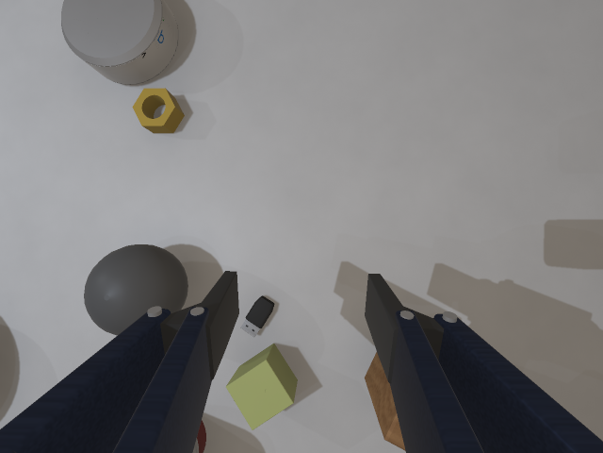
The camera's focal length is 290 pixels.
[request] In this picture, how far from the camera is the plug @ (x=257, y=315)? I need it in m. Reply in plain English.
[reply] About 0.231 meters from the camera.
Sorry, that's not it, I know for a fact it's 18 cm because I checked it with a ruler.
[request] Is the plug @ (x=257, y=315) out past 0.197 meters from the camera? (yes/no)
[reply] No
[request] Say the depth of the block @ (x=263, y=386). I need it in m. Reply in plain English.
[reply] It's 0.157 meters away.
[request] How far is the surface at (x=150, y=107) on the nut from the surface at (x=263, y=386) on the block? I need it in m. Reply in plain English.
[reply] I get 0.19 meters.
